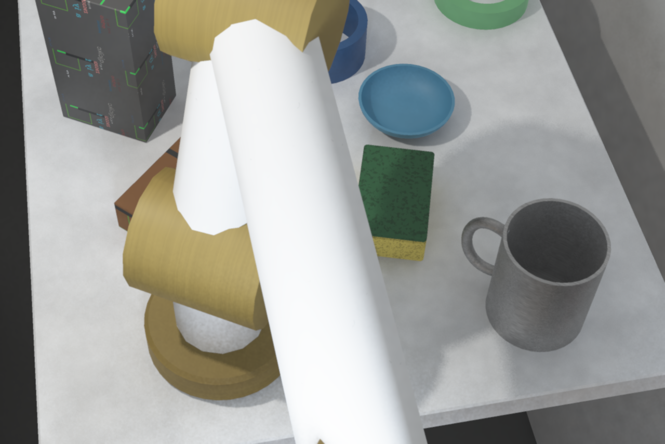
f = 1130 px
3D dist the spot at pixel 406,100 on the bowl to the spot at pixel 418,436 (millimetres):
565
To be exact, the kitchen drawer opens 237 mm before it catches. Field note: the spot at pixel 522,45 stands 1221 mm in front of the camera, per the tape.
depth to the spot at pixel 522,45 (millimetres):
1221
